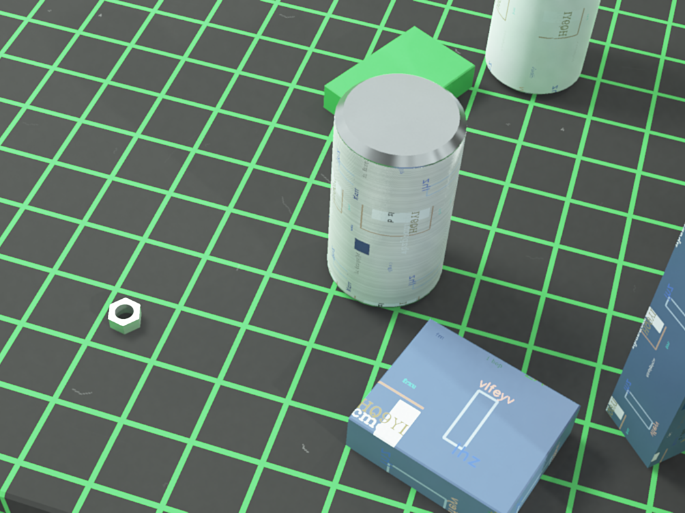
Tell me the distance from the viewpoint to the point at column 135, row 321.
24.4 inches.
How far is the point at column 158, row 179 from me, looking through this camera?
27.3 inches.
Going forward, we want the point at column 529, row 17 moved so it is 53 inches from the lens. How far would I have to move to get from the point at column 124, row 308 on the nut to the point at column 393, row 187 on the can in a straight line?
6.8 inches.
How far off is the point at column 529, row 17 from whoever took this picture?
27.7 inches.
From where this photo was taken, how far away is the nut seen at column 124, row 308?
24.7 inches.
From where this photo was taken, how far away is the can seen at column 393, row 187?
22 inches.
